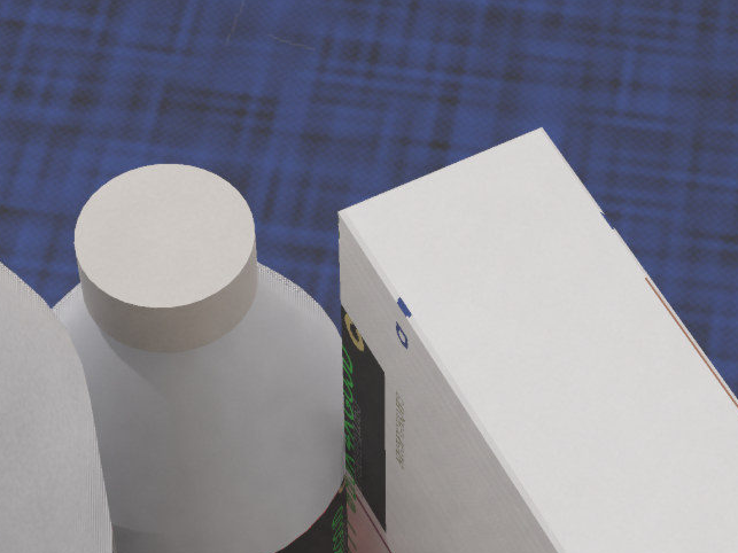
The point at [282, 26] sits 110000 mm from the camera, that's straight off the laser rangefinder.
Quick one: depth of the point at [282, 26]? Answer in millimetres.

It looks closer to 676 mm, so I'd double-check that 110000 mm.

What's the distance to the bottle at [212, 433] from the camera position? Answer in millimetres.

461 mm

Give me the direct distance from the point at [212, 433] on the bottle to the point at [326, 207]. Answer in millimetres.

187 mm

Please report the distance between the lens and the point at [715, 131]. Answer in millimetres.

655 mm

